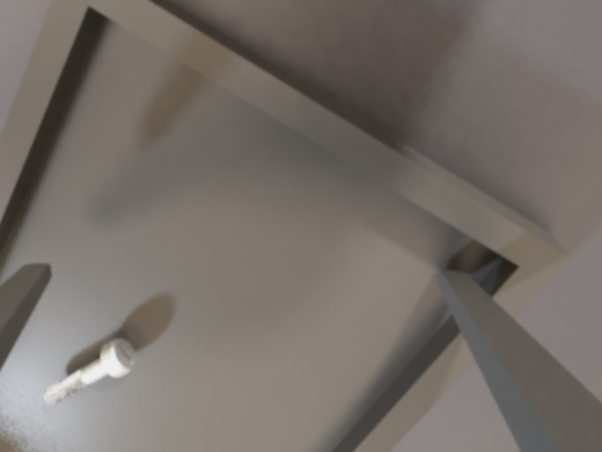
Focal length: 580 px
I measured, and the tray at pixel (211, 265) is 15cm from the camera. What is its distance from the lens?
15cm.
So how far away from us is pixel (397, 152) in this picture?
12.5cm.
